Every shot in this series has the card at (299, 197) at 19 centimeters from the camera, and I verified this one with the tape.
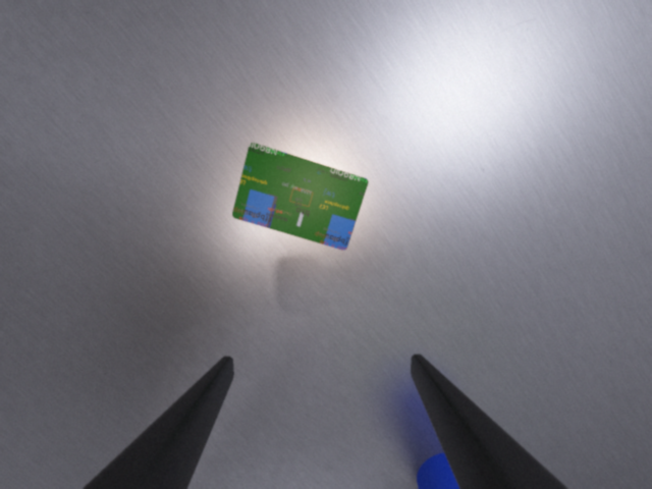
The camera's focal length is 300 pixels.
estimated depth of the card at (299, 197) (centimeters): 19
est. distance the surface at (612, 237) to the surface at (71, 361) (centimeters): 38.1
